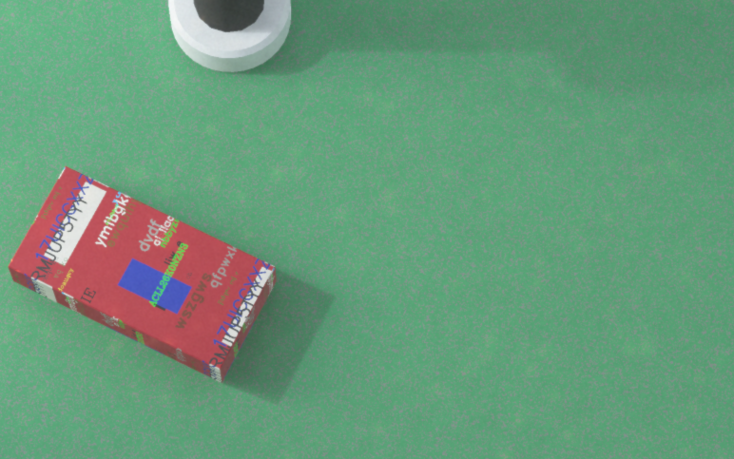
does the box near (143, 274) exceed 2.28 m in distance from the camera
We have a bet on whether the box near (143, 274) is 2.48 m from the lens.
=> No.
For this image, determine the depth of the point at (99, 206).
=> 1.87 m.
